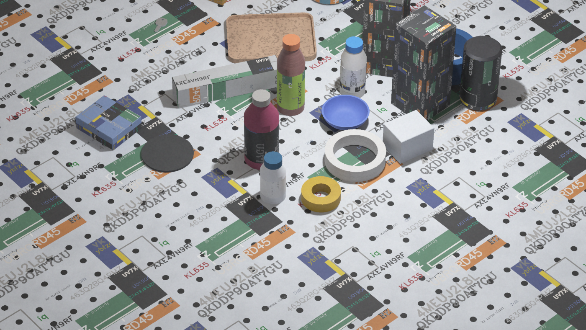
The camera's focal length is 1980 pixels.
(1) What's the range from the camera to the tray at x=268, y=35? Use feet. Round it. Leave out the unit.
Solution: 12
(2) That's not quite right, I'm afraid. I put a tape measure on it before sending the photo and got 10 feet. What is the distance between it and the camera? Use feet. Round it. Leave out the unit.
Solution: 10
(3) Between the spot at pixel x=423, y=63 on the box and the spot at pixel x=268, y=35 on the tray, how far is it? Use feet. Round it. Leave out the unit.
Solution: 1
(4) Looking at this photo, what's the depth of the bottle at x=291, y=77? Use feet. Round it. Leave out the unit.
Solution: 9
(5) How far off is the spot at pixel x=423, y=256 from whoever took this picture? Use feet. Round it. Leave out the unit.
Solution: 9
